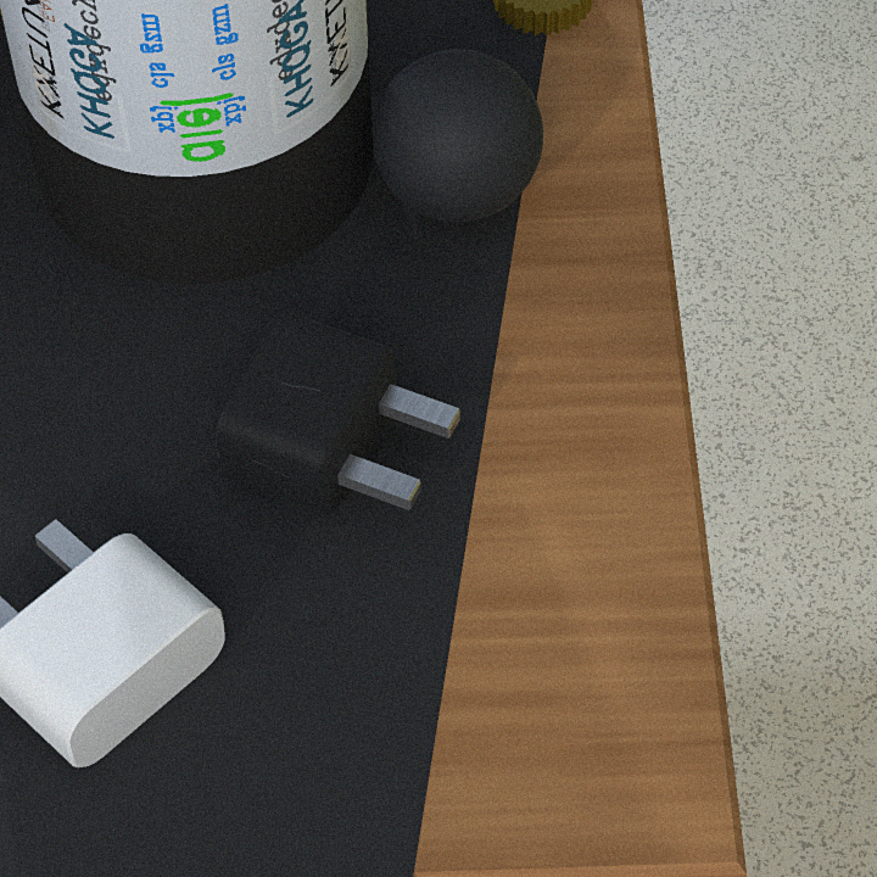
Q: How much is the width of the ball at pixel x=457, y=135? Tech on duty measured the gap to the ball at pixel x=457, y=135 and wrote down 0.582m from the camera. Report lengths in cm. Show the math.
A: Distance ≈ 58.2 cm, as given
Opposite edges: (397, 196), (518, 74)
Apparent size = √((518 - 397)² + (196 - 74)²) = 172 px
Focal length ≈ 2350 px
Real size = distance × apparent size / focal length = 58.2 × 172 / 2350 = 4.3 cm
